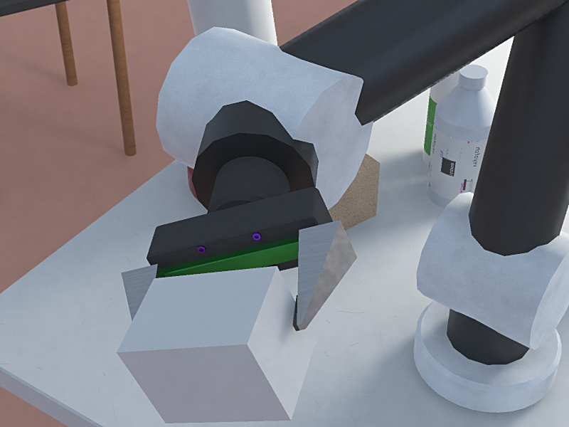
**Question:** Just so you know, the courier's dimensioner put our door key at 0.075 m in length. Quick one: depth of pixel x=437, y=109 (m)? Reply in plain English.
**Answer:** Roughly 1.046 m.

